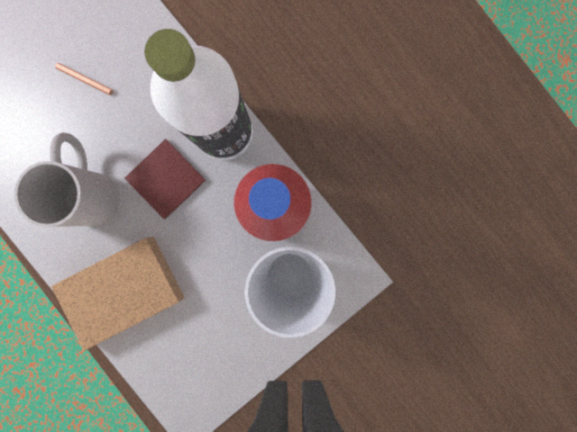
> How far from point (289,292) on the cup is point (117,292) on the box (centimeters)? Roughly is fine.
20 cm.
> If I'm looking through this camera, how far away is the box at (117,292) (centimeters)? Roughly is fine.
44 cm.
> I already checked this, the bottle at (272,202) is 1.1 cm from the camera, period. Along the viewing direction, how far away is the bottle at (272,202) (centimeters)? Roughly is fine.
That 1.1 cm doesn't fit this picture. I'd estimate 28 cm.
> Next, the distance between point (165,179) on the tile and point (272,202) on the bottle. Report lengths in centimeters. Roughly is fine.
23 cm.
